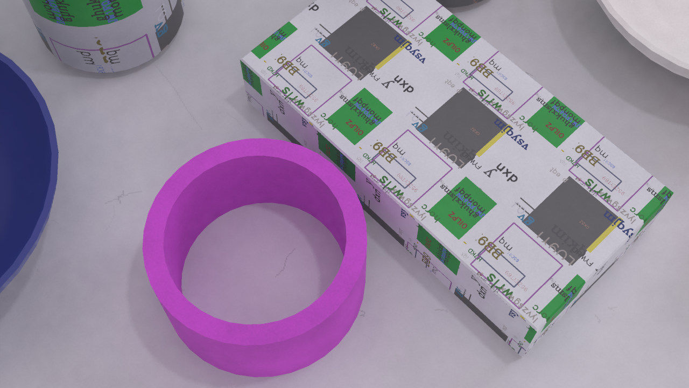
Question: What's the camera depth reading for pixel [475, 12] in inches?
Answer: 20 inches.

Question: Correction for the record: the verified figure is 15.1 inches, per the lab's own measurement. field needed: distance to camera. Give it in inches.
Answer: 15.1 inches.

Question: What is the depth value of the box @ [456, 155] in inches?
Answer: 12.7 inches.

